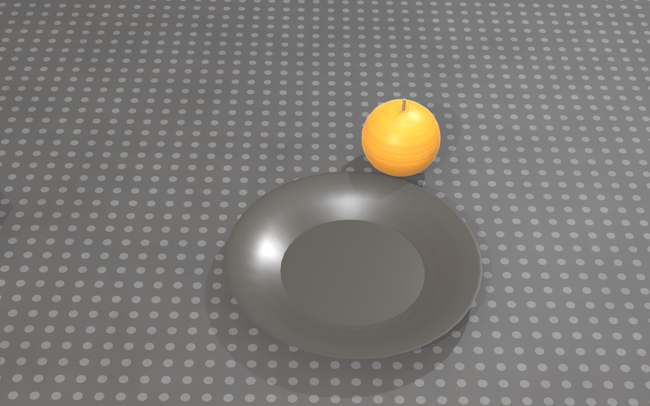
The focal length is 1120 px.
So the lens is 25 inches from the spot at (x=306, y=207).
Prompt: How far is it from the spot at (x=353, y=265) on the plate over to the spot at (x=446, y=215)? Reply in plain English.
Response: The direct distance between the spot at (x=353, y=265) on the plate and the spot at (x=446, y=215) works out to 2.4 inches.

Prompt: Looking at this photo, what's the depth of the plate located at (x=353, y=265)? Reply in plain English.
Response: The plate located at (x=353, y=265) is at a depth of 24 inches.

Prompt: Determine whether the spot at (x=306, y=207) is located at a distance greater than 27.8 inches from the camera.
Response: Nope

